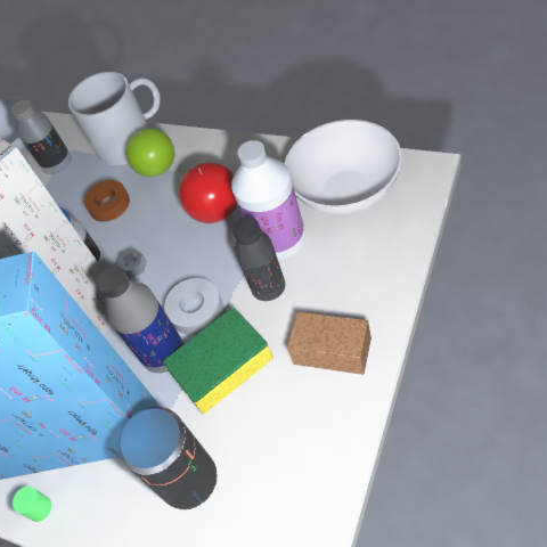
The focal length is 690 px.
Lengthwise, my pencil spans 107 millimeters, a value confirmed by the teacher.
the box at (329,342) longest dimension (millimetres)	86
